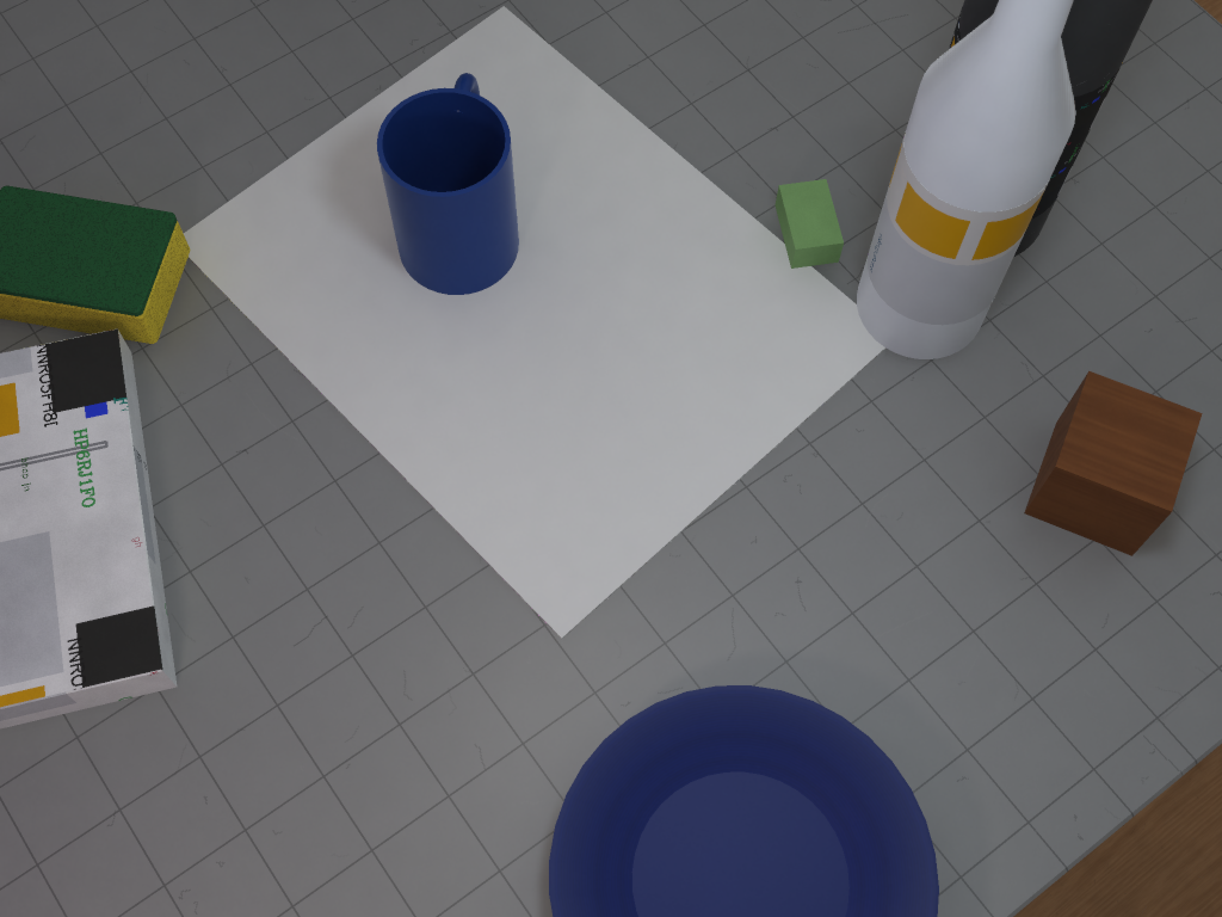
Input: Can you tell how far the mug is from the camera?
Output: around 0.878 m
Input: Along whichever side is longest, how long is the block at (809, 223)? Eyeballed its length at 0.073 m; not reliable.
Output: around 0.051 m
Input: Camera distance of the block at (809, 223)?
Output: around 0.883 m
